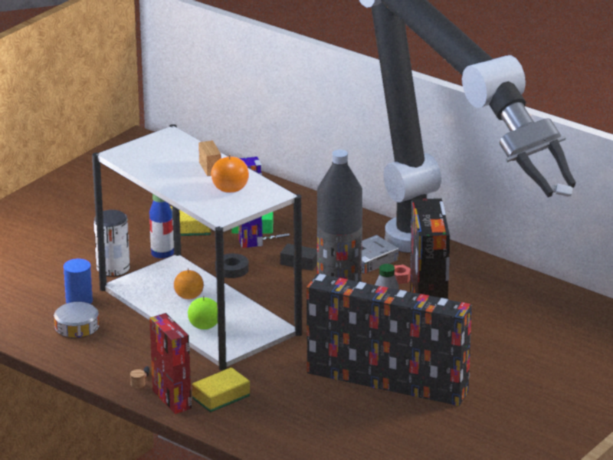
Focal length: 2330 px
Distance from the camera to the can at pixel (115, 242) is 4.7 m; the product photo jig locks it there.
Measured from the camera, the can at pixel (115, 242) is 4.7 m away.
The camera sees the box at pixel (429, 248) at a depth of 4.5 m.
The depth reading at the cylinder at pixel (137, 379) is 4.4 m.
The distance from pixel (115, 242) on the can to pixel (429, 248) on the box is 0.7 m.
